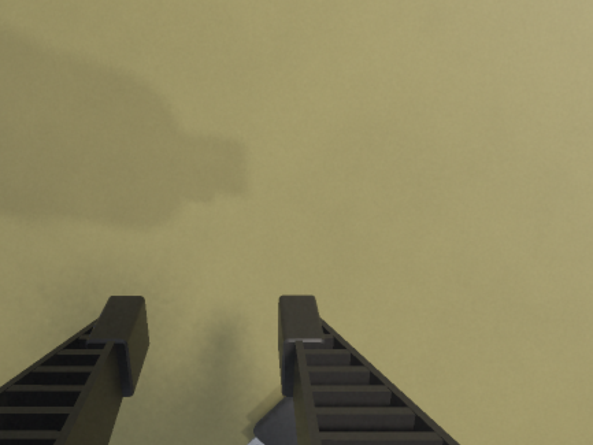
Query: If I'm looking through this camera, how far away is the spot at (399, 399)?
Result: 84 millimeters.
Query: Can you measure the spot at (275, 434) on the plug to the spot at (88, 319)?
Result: 102 millimeters.
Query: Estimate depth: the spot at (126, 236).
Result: 208 millimeters.
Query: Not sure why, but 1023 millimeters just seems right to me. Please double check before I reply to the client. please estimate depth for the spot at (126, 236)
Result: 208 millimeters.
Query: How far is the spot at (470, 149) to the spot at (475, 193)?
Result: 15 millimeters.
